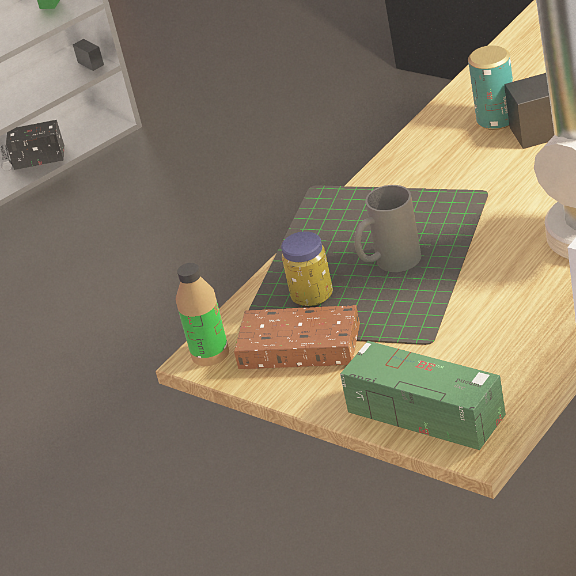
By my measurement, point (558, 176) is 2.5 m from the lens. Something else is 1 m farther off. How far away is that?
3.5 m
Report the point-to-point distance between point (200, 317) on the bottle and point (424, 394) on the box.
0.36 m
